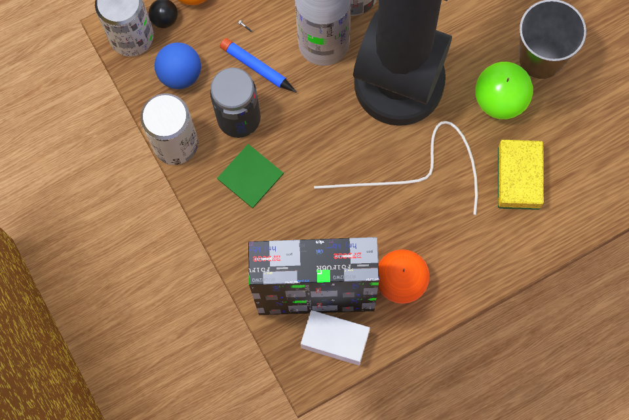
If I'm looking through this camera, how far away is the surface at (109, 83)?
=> 2.66 meters
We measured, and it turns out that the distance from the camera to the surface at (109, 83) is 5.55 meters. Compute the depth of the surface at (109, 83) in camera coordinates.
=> 5.55 meters
